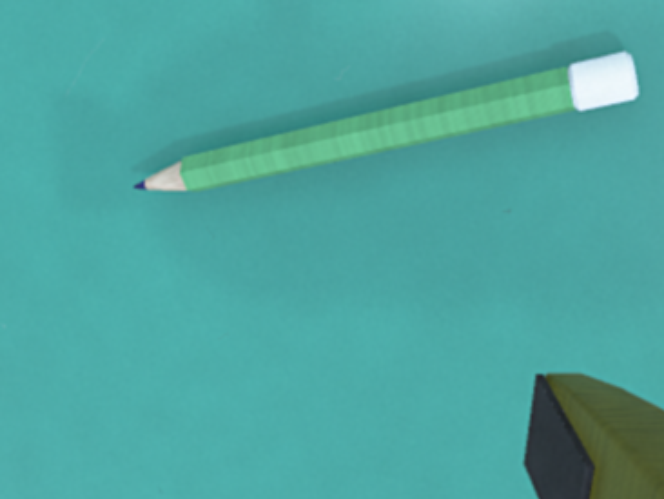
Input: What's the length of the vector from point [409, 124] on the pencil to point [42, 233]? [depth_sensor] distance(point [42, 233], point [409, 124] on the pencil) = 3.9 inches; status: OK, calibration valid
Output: You said it's 3.9 inches.
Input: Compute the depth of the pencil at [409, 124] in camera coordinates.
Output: The depth is 5.6 inches.
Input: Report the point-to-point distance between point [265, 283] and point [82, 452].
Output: It comes to 3.5 inches.
